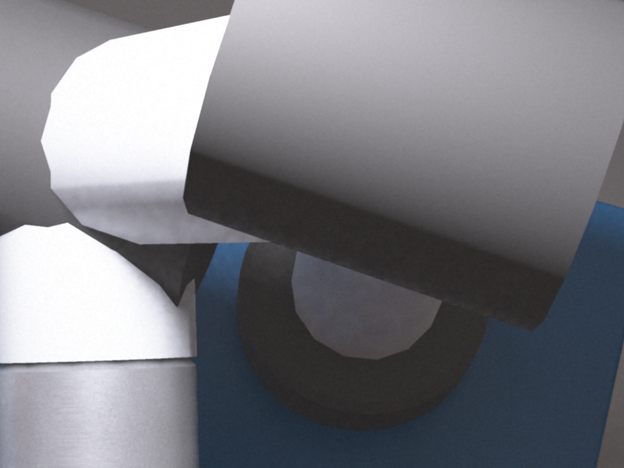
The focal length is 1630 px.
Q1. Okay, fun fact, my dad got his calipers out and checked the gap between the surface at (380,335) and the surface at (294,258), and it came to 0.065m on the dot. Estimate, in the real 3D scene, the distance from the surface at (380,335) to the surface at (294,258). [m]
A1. 0.065m

